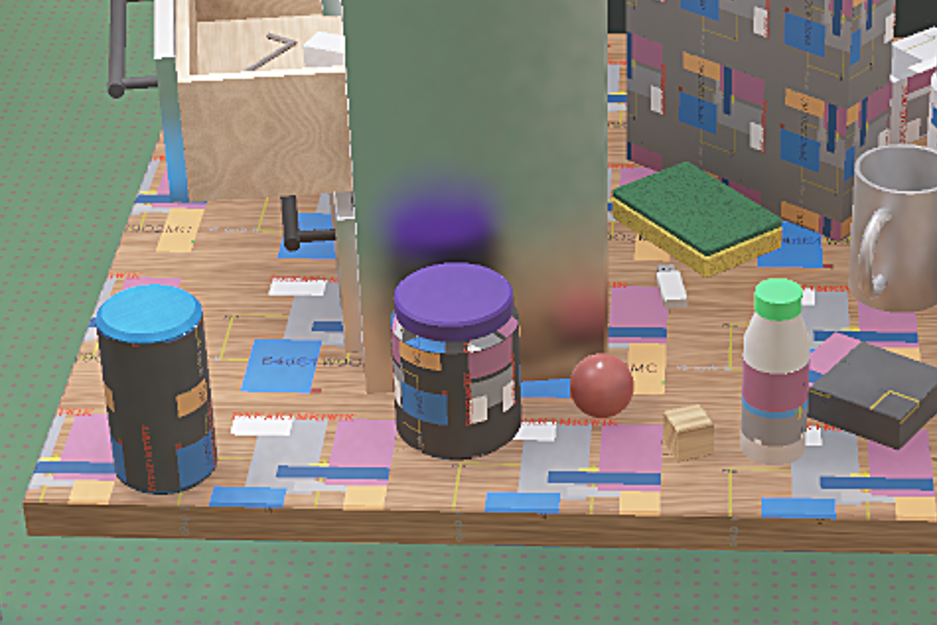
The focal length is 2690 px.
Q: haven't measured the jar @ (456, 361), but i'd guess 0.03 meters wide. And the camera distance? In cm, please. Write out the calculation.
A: True size ≈ 8.1 cm
Edge pixels: (393, 360), (519, 360)
Apparent size = 519 − 393 = 126 px
Distance = focal length × true size / apparent size = 2690 × 8.1 / 126 = 172.9 cm
